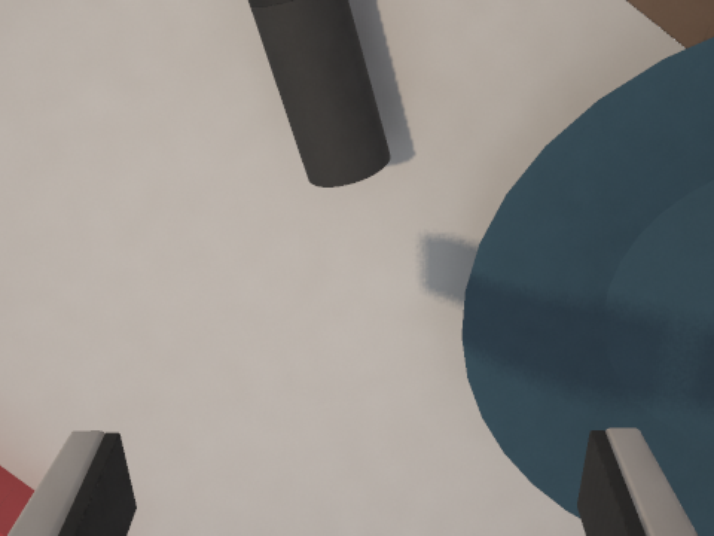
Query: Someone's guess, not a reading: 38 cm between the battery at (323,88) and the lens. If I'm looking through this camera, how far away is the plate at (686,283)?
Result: Roughly 18.8 cm.
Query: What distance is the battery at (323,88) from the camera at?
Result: Roughly 16.3 cm.
